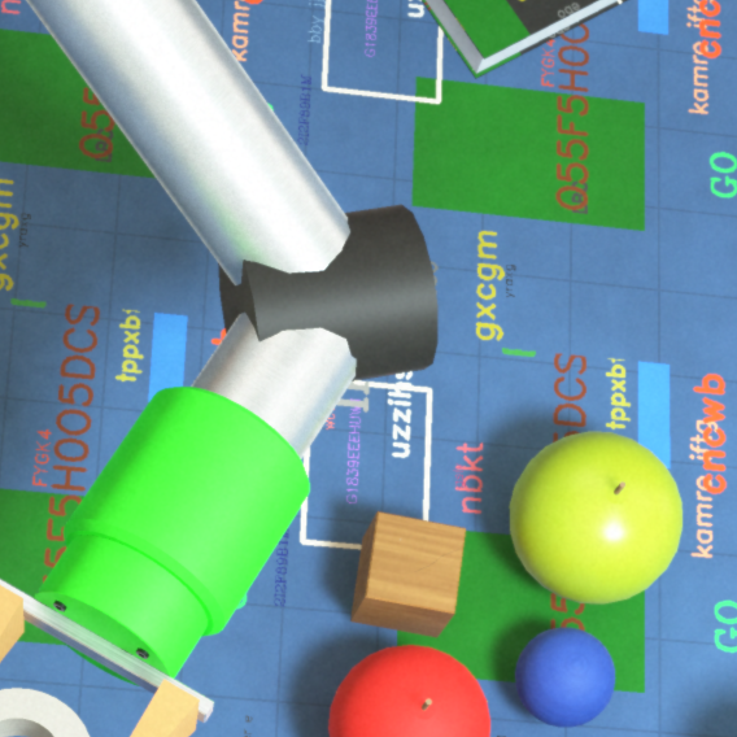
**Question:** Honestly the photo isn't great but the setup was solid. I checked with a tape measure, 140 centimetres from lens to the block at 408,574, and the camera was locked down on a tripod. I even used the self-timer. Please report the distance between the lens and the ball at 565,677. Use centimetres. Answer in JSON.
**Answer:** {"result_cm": 139}

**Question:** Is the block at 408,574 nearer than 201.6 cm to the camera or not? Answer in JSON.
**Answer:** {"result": true}

